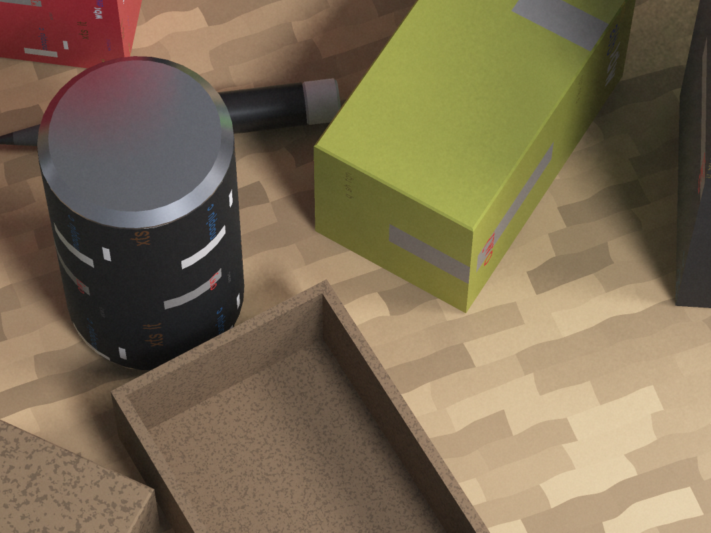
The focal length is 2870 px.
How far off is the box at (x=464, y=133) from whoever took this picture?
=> ~40.1 inches
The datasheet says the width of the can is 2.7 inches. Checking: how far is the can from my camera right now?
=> ~39.4 inches
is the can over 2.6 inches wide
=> yes
